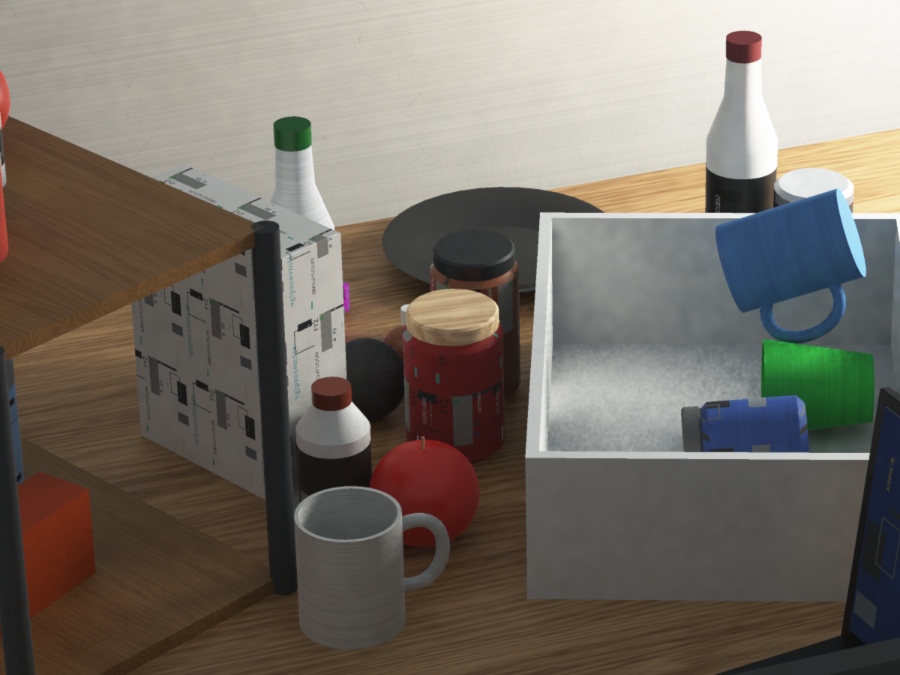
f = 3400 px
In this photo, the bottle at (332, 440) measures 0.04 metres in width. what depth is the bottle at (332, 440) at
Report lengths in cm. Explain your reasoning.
True span ≈ 4.0 cm, as given
Edges: (296, 440), (370, 437)
Span in pixels = sqrt((370 - 296)^2 + (440 - 437)^2) = 74 px
Depth = focal length * true span / span in pixels = 3400 * 4.0 / 74 = 183.8 cm
